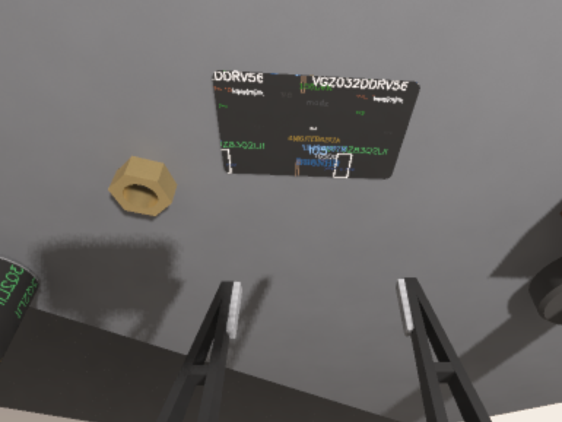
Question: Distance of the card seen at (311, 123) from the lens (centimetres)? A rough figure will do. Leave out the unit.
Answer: 17

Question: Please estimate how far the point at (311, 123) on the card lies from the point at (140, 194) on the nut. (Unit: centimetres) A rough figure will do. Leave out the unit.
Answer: 10

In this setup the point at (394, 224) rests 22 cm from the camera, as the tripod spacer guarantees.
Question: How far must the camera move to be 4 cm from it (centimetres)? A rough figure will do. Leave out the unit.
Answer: 18

